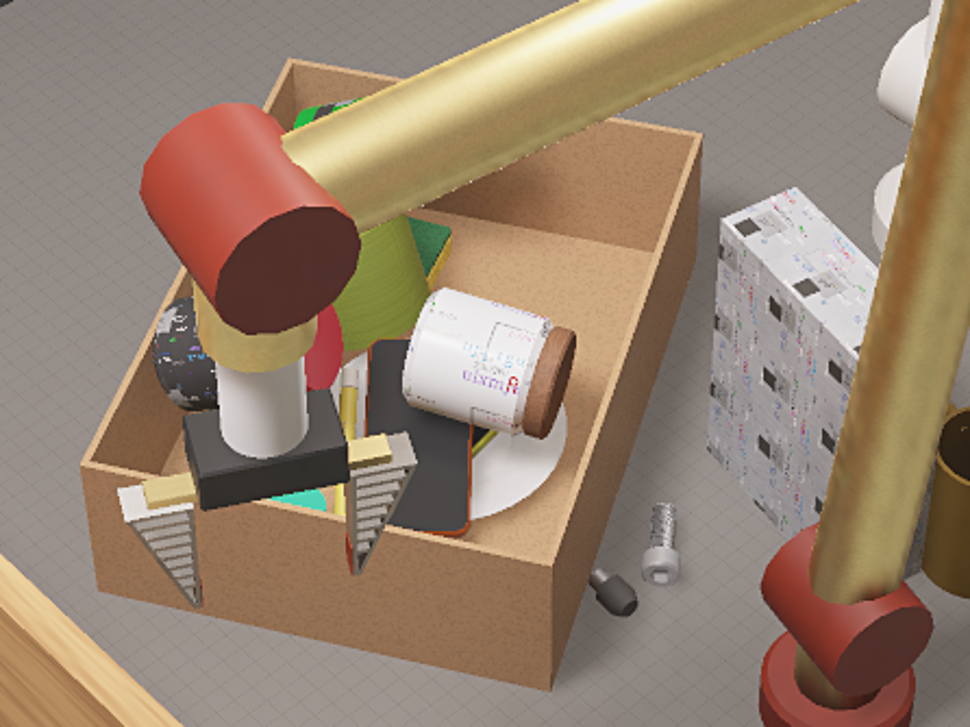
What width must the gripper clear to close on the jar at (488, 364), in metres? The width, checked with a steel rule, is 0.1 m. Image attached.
0.1 m
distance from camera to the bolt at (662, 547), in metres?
1.9 m
